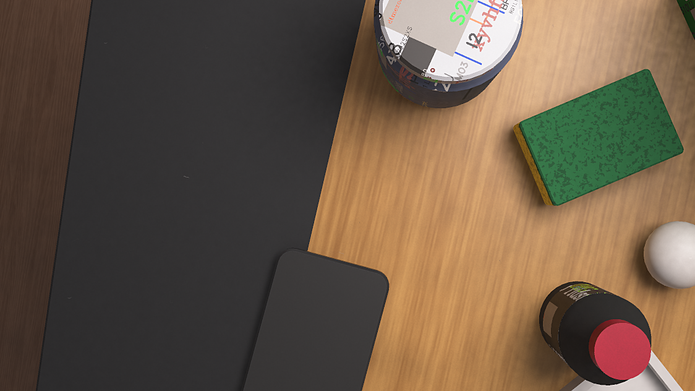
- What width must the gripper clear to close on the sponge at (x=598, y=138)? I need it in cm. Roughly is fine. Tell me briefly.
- 6 cm or so.
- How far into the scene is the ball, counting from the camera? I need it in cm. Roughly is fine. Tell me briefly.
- Approximately 52 cm.
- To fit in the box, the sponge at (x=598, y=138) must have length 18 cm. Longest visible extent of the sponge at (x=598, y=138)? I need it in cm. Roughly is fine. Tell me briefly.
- Approximately 9 cm.
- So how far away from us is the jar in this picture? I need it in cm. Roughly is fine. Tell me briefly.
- About 44 cm from the camera.
